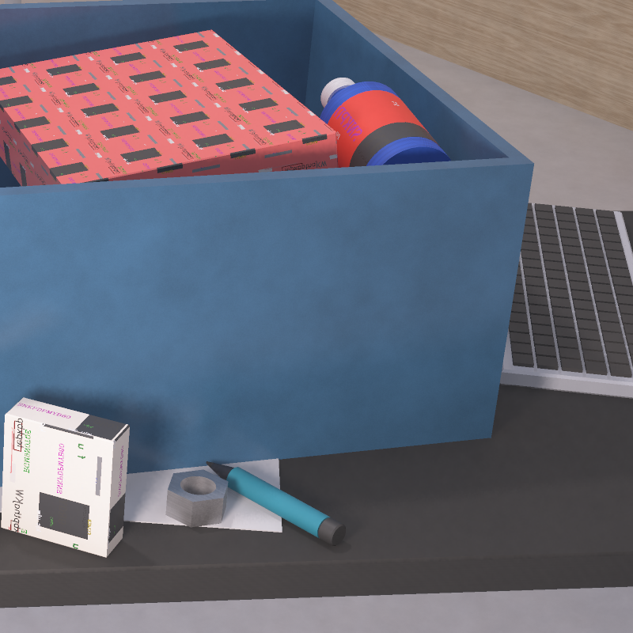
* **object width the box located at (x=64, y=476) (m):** 0.08
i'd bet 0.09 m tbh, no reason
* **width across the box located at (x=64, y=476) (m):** 0.08
